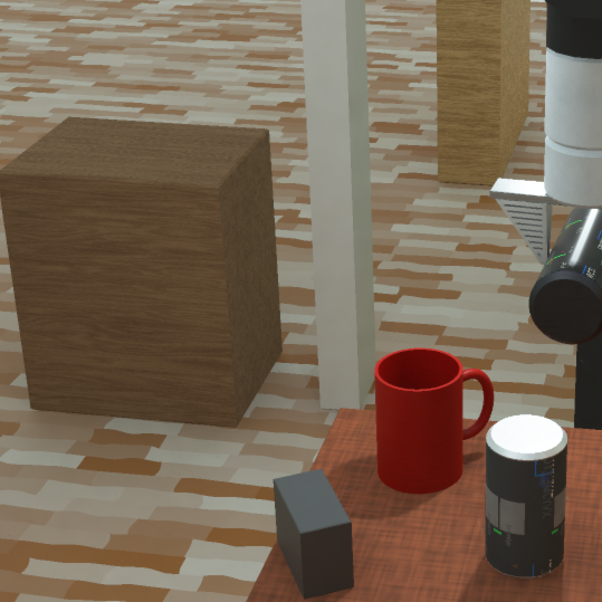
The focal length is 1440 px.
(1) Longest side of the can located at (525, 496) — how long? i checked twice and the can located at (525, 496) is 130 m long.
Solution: 130 m can't be right. It looks like about 133 mm.
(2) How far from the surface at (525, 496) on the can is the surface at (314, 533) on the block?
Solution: 170 mm
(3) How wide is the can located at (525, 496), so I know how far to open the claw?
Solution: 63 mm
